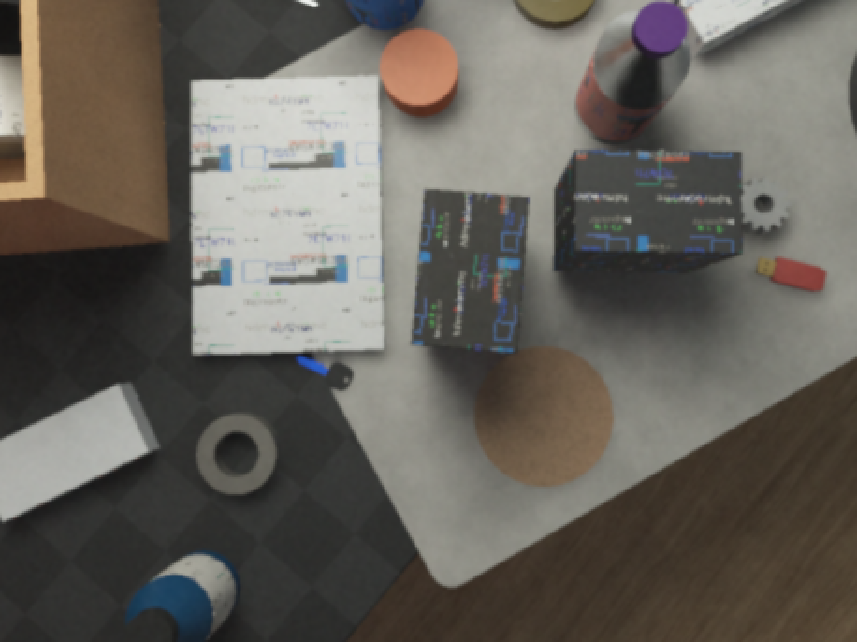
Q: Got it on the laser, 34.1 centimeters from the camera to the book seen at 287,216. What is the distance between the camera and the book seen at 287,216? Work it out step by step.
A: Distance from the camera ≈ 34.1 cm (from the question)
Answer: 34.1 cm
